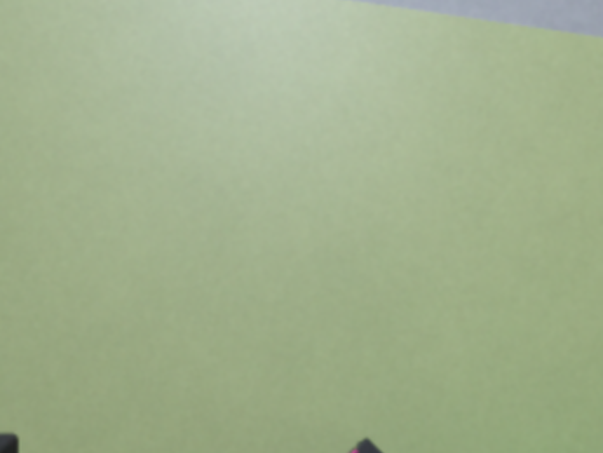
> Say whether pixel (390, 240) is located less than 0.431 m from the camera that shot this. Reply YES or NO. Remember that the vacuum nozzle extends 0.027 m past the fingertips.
YES
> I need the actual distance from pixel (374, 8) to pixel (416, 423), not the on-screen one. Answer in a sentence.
My estimate is 0.177 m.
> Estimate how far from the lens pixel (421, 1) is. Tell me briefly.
Depth: 1.414 m.
